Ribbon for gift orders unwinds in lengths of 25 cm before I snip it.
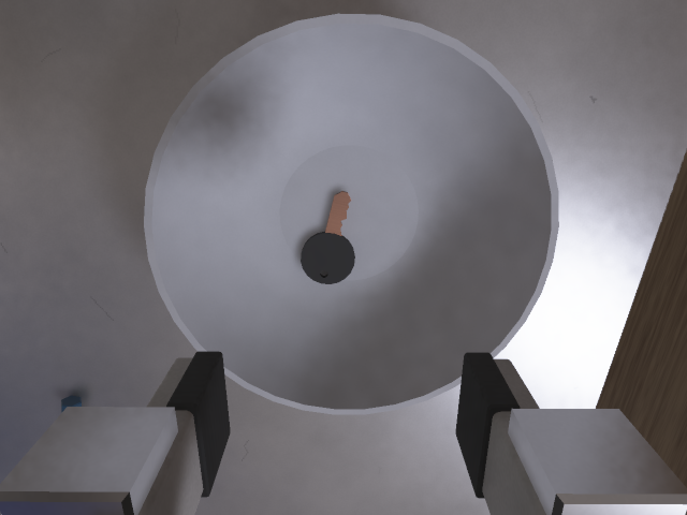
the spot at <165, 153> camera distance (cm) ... 17
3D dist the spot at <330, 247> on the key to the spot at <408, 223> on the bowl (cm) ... 4
